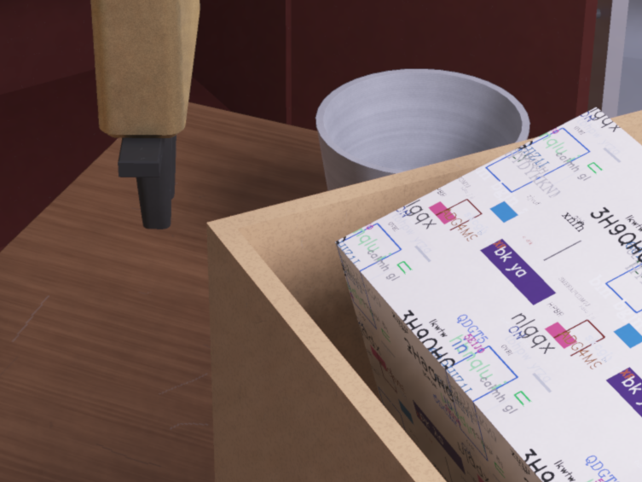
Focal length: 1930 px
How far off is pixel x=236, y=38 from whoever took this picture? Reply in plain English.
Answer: 1.896 m or so.
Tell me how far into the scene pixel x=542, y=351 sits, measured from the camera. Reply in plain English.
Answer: 0.401 m, roughly.
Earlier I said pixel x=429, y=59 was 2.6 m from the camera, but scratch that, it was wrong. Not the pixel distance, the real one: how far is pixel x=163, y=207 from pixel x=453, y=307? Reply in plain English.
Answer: Around 0.244 m.
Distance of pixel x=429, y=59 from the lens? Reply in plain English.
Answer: 1.664 m.
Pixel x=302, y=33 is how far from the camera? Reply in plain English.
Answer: Approximately 1.789 m.
